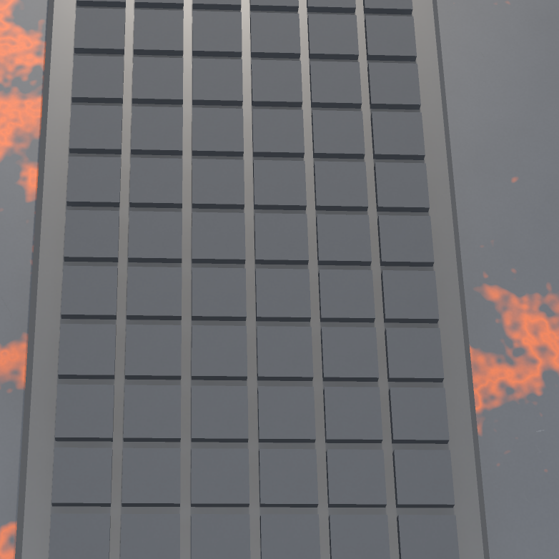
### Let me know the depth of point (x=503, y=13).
50.5cm

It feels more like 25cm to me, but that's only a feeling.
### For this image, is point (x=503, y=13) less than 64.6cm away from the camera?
yes

